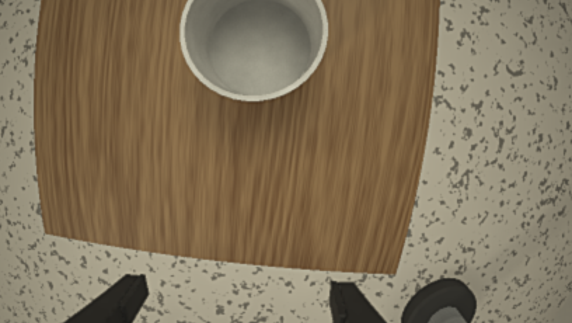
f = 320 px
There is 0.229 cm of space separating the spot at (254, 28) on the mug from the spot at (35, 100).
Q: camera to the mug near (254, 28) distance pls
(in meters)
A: 0.248 m
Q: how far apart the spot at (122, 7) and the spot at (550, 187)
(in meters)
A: 0.48 m
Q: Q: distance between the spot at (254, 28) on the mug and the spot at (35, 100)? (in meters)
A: Roughly 0.229 m. The 0.229 cm figure must have the wrong number or unit.
